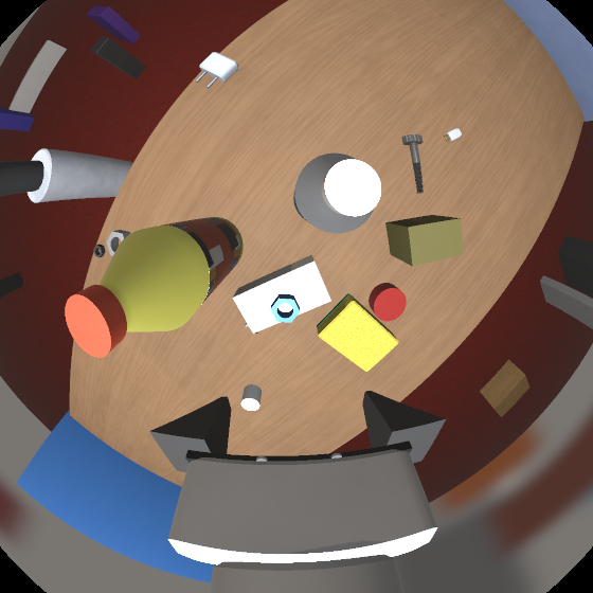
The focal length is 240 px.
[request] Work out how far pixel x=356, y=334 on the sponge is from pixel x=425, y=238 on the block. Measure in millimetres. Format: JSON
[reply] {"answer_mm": 135}
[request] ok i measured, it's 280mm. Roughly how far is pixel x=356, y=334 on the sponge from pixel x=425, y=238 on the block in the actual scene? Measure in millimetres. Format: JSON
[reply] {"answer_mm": 280}
